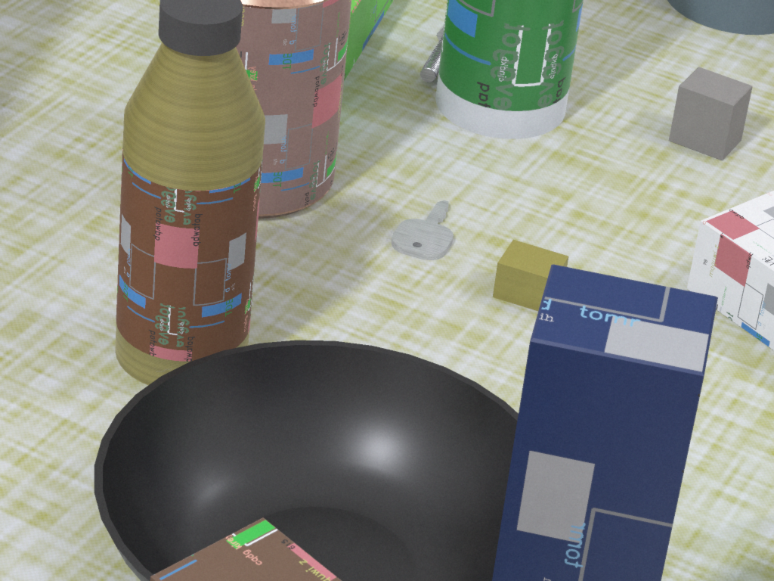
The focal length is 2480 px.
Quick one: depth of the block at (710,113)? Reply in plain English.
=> It's roughly 113.5 centimeters from the lens.
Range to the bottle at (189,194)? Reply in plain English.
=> 91.4 centimeters from the camera.
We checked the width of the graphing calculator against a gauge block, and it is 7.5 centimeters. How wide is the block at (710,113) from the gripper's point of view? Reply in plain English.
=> That'd be about 3.5 centimeters.
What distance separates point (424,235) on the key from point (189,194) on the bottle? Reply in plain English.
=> It's about 17.6 centimeters.
